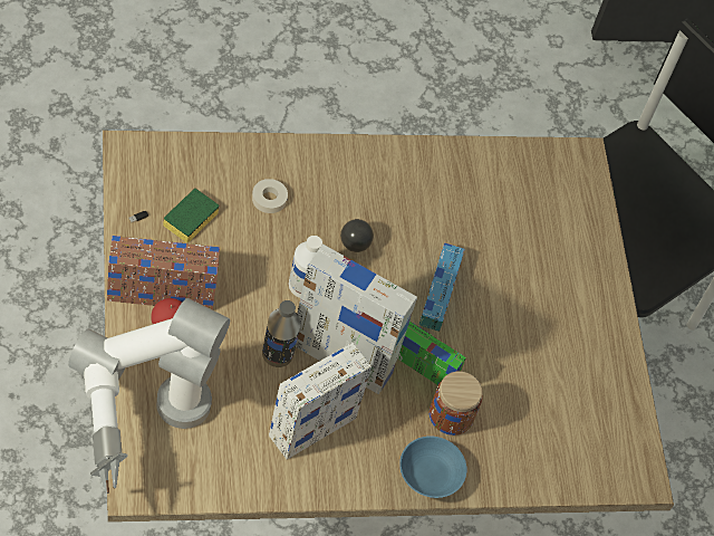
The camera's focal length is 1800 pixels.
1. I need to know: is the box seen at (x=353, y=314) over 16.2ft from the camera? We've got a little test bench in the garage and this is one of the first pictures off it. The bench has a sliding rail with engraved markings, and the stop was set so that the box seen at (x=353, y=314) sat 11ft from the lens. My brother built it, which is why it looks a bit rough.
No
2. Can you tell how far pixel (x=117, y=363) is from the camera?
Approx. 10.7ft
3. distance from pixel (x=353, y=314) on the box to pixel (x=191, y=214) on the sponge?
Approx. 1.6ft
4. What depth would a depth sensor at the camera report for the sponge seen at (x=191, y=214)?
Approx. 12ft
